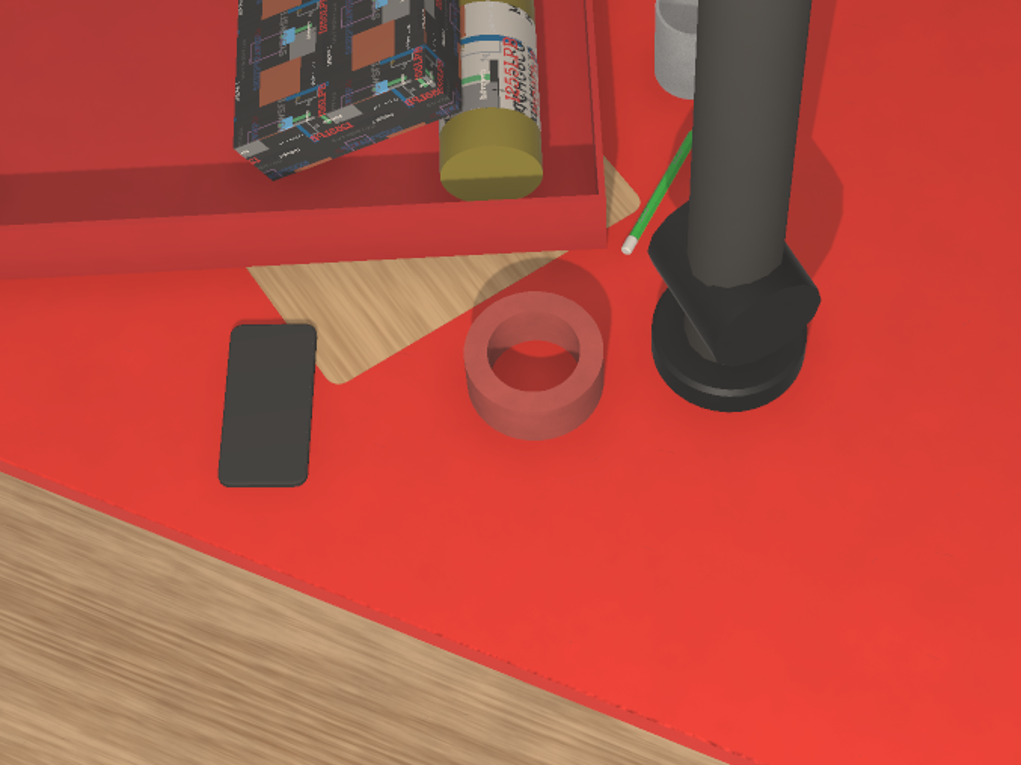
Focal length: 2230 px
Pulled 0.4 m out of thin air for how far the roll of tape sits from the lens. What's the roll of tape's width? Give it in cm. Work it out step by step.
Depth ~ 180.9 cm
Endpoints: (465, 365), (602, 365)
Span in the image = 602 - 465 = 137 px
Real span = depth * span in the image / focal length = 180.9 * 137 / 2230 = 11.1 cm
